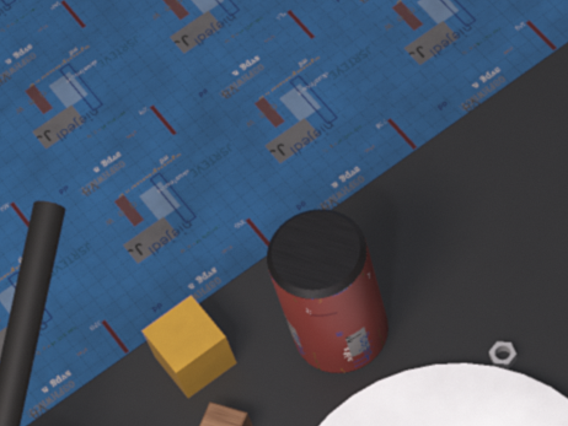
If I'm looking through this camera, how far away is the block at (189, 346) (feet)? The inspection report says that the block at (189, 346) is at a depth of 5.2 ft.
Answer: The depth of the block at (189, 346) is 5.2 ft.
